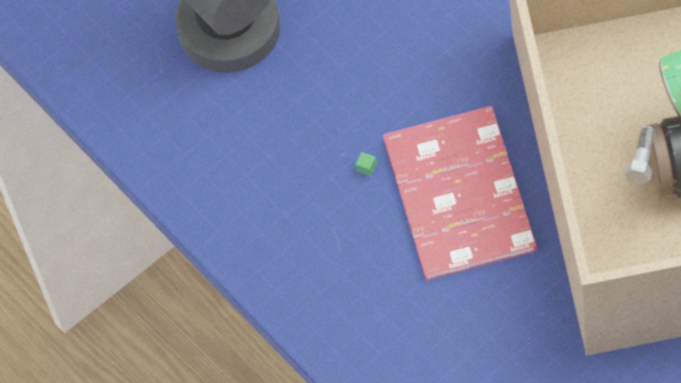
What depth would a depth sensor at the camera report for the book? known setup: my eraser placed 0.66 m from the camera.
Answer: 3.52 m.
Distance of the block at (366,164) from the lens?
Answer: 3.53 m.
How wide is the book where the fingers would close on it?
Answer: 0.12 m.
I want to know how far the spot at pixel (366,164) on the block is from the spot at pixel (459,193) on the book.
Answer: 0.11 m.
